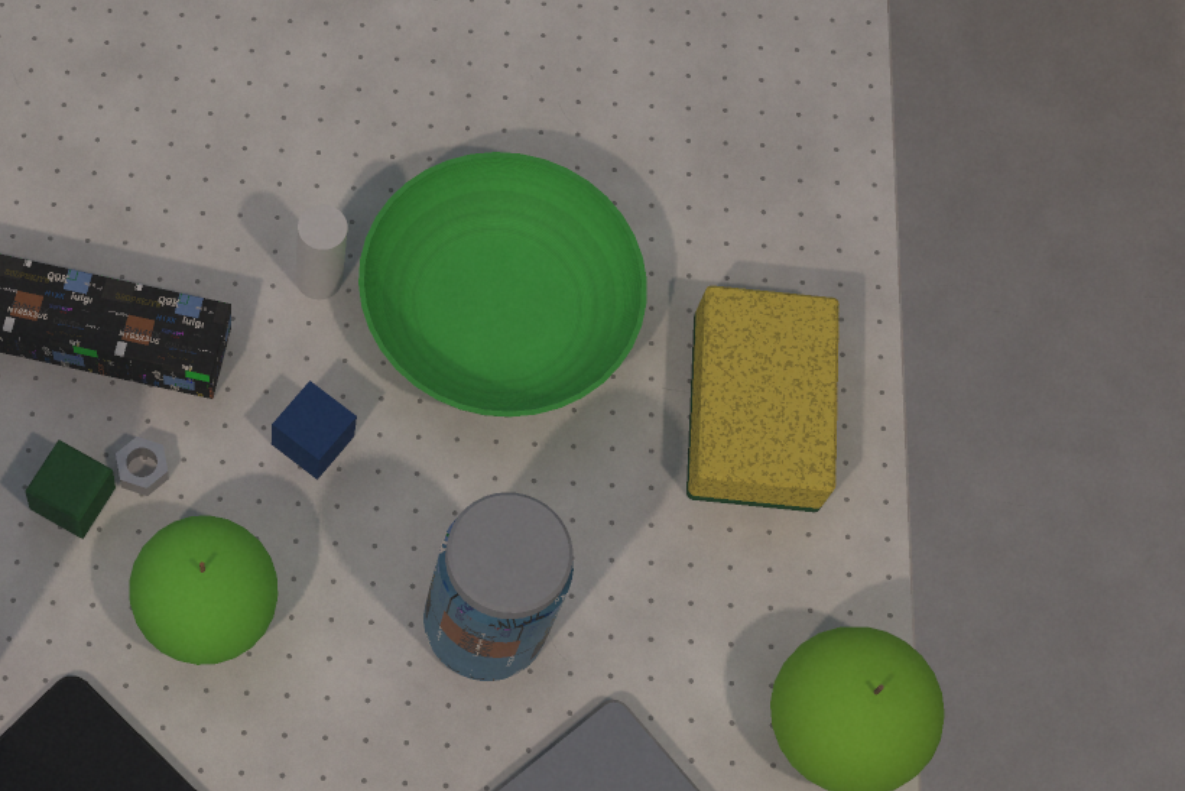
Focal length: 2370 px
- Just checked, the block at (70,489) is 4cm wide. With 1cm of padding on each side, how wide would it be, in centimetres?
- That comes to 6cm.
